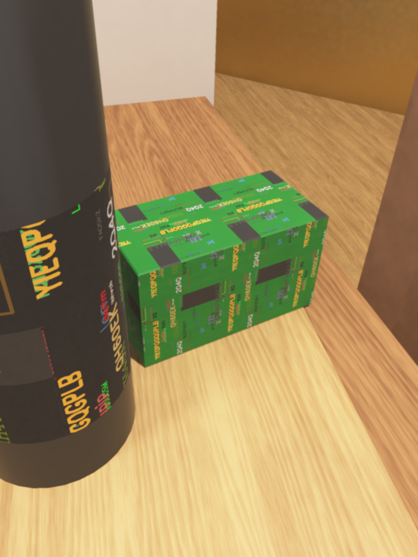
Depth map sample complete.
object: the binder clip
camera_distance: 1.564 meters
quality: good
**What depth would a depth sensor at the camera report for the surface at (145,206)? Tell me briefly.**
The camera is 0.328 meters from the surface at (145,206).

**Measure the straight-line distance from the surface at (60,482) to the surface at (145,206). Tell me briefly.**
Around 0.163 meters, point to point.

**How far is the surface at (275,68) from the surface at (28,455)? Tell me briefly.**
Around 2.64 meters, point to point.

